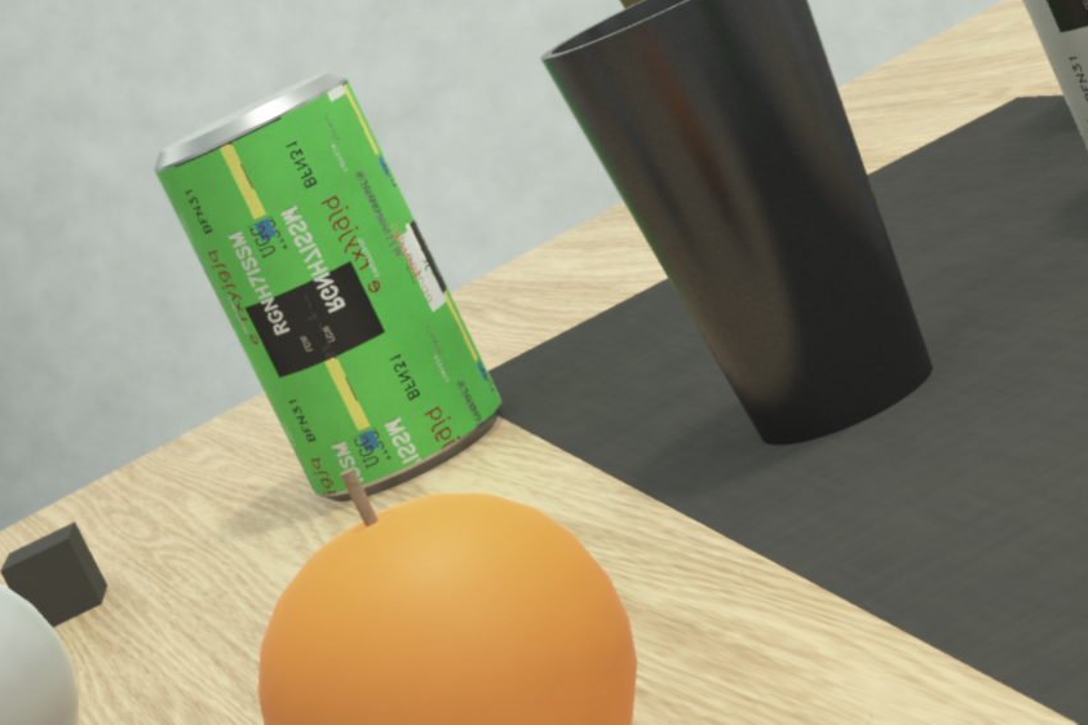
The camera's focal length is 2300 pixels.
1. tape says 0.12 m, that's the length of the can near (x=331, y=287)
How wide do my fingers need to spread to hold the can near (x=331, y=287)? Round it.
0.06 m
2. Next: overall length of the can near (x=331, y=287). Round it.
0.12 m
